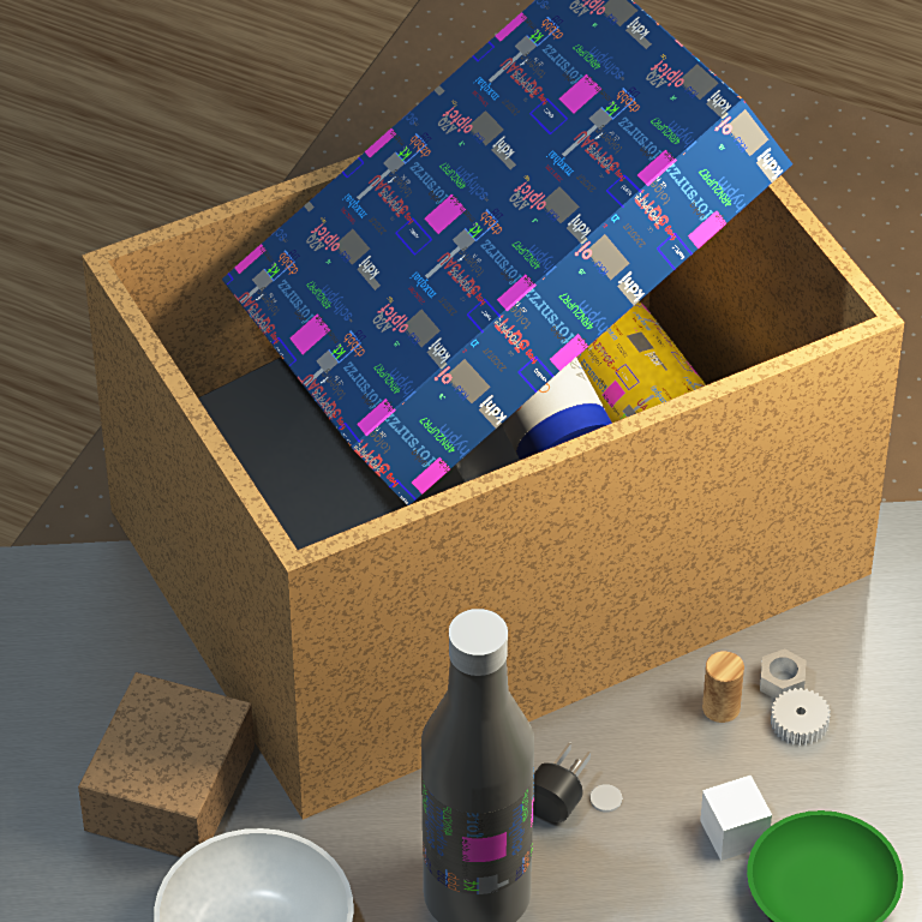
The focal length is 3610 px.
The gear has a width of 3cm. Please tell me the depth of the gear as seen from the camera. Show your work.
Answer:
Physical size = 3.0 cm (your figure)
Edges: (771, 716), (828, 716)
Size in the image = 828 - 771 = 57 px
Depth = focal length × physical size / size in the image = 3610 × 3.0 / 57 = 190.0 cm
